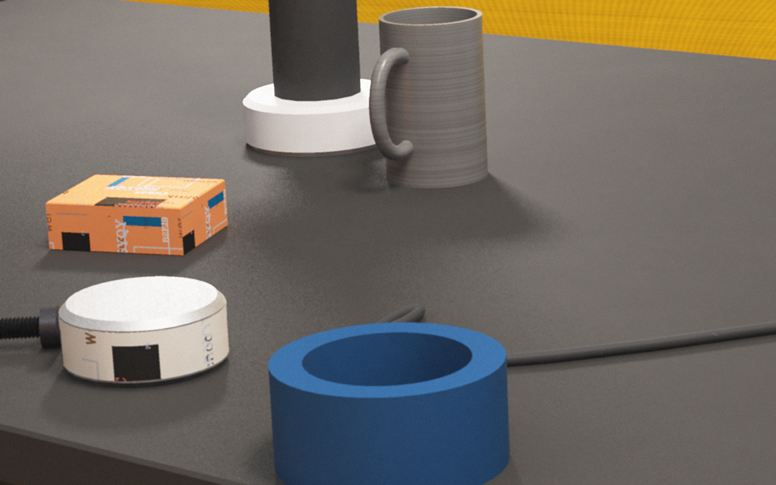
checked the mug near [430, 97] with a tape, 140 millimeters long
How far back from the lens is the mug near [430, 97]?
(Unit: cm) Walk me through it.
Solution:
True size = 14.0 cm, as given
Edge pixels: (423, 7), (430, 187)
Size in the image = √((430 − 423)² + (187 − 7)²) = 180 px
Focal length ≈ 2400 px
Depth = focal length × true size / size in the image = 2400 × 14.0 / 180 = 186.7 cm
